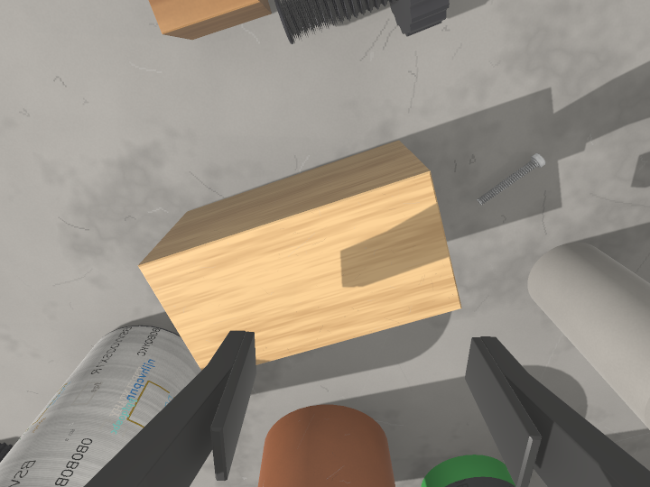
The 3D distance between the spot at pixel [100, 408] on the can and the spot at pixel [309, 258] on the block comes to 10.6 cm.
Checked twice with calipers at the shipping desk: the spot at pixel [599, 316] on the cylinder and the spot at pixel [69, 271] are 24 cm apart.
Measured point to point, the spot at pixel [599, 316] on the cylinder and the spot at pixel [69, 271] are 24 cm apart.
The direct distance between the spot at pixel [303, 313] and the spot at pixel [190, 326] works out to 4.2 cm.
